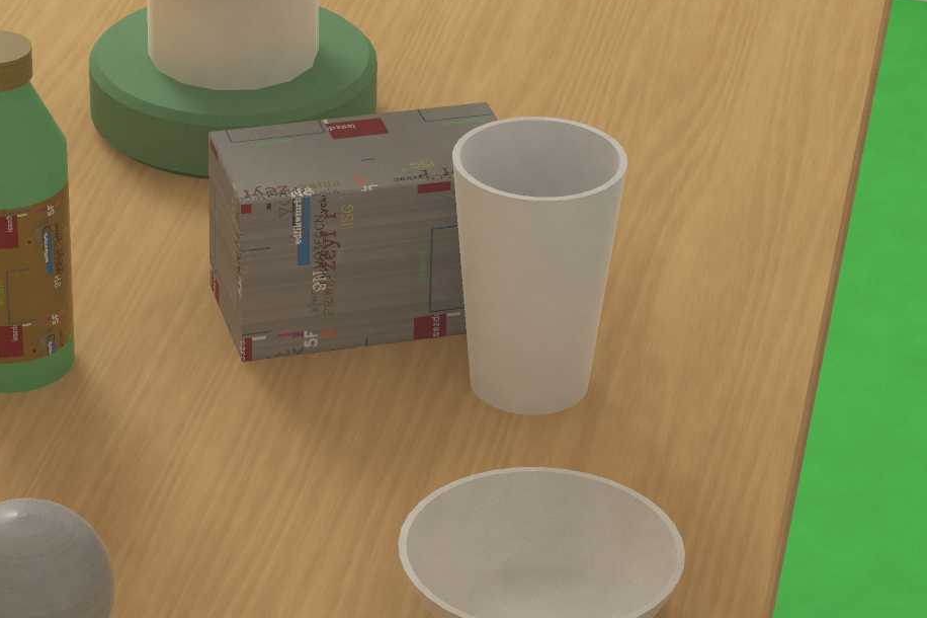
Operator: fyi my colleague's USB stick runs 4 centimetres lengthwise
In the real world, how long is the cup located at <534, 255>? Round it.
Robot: about 13 centimetres
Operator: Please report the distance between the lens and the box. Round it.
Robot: about 138 centimetres
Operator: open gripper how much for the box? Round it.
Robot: about 11 centimetres
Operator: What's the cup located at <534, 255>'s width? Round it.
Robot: about 6 centimetres
